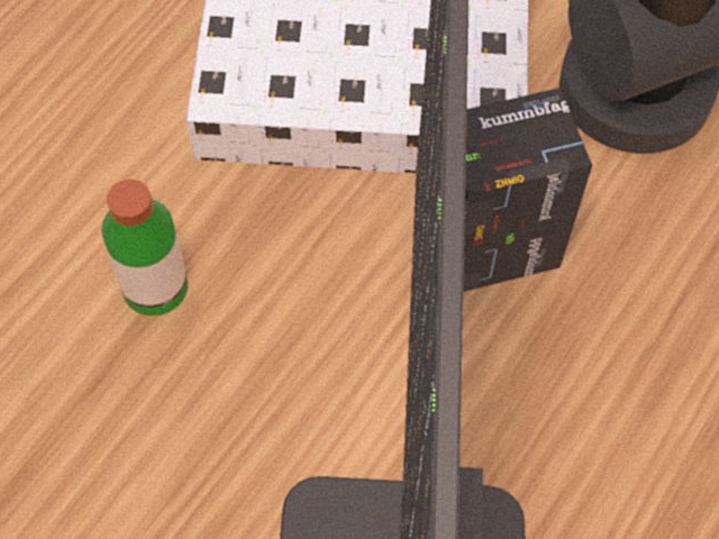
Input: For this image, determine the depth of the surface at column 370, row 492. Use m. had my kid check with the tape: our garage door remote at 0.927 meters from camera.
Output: 0.886
